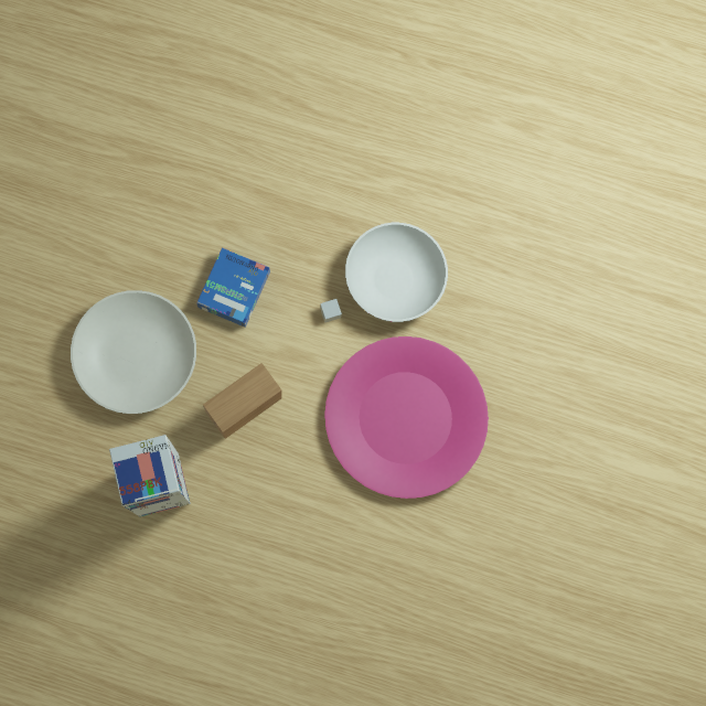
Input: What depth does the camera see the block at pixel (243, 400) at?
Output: 1.6 m.
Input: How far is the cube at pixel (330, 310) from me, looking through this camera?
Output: 1.7 m.
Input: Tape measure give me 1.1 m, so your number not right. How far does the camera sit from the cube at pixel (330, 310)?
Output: 1.1 m.
